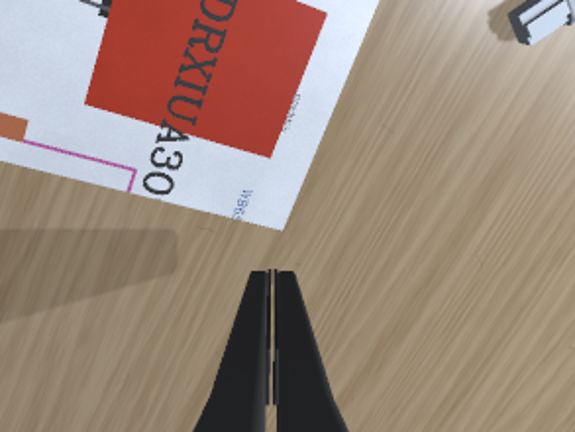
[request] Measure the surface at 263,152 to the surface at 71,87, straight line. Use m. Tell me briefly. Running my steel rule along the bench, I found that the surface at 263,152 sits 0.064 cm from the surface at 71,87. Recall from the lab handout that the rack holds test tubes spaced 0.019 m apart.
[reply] That 0.064 cm doesn't fit this picture. I'd estimate 0.064 m.
